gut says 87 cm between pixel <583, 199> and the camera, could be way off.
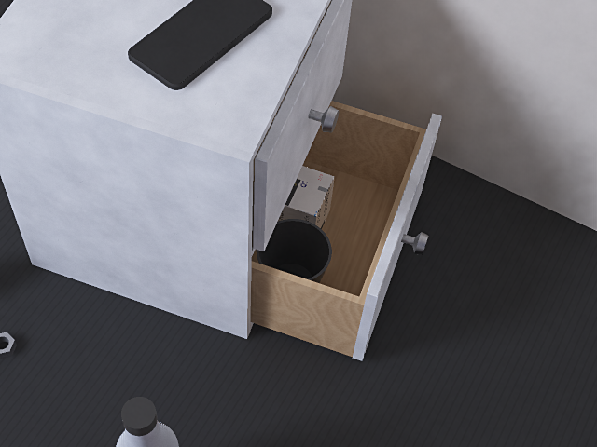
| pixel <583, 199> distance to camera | 121.4 cm |
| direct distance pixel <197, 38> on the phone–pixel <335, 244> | 37.8 cm |
